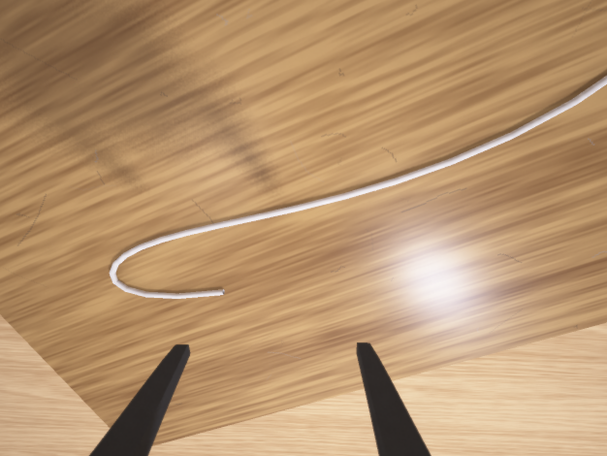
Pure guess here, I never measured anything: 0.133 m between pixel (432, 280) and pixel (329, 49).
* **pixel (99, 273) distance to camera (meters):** 0.172
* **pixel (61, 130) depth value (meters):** 0.142
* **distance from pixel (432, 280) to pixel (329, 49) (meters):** 0.135
